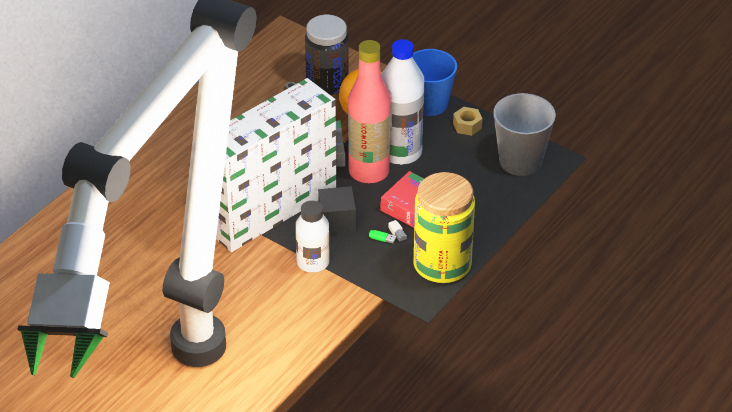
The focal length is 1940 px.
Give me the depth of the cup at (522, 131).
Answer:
2.86 m
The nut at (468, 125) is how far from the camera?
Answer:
2.89 m
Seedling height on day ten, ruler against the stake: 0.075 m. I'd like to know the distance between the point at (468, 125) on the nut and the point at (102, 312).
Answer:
0.83 m
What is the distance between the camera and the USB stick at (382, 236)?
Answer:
2.73 m
